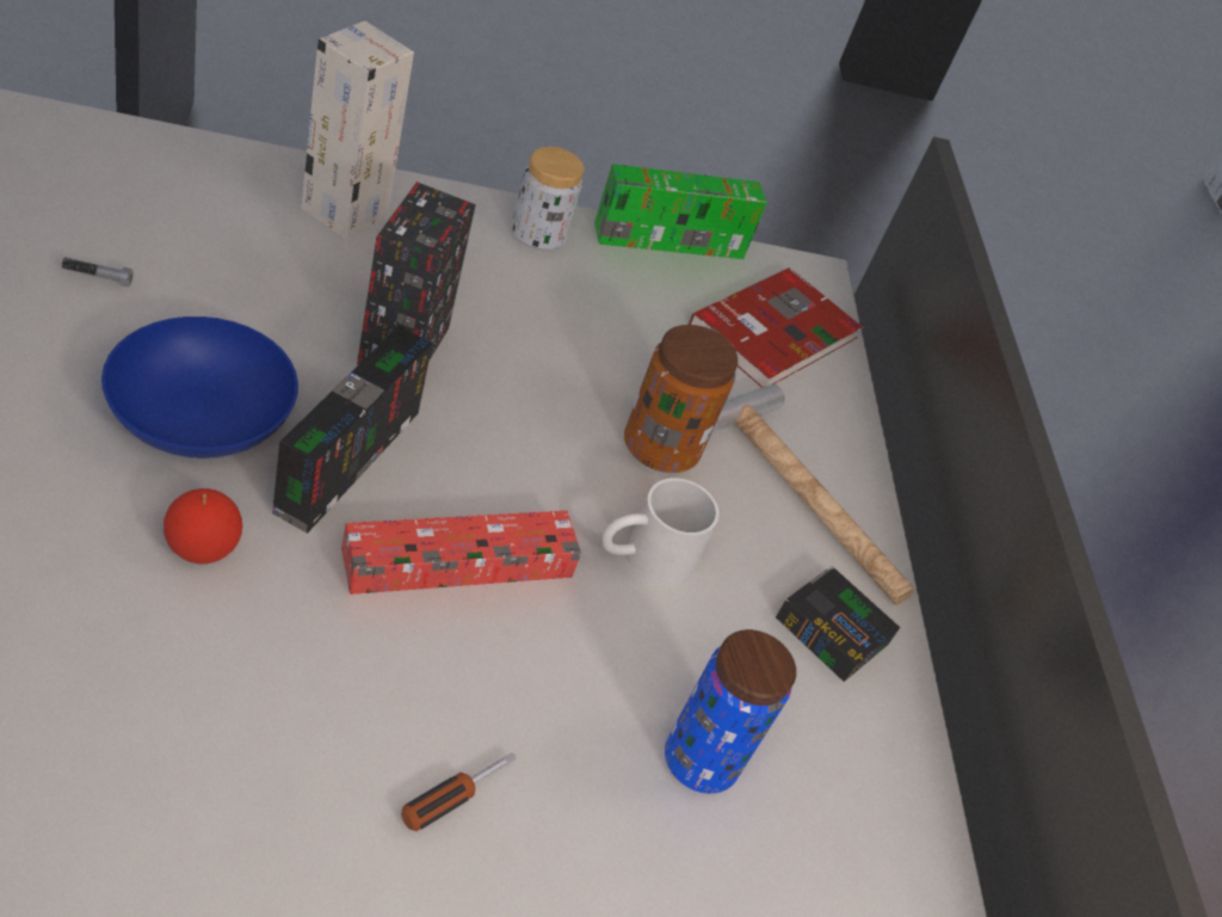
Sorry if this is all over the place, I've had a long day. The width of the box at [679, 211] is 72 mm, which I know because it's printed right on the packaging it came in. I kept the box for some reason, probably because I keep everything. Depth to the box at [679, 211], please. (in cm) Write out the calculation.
True span = 7.2 cm (given)
Endpoints: (676, 251), (685, 173)
Span in the image = sqrt((685 - 676)**2 + (251 - 173)**2) = 79 px
Focal length ~ 1310 px
Distance from the camera = focal length * true span / span in the image = 1310 * 7.2 / 79 = 119.4 cm
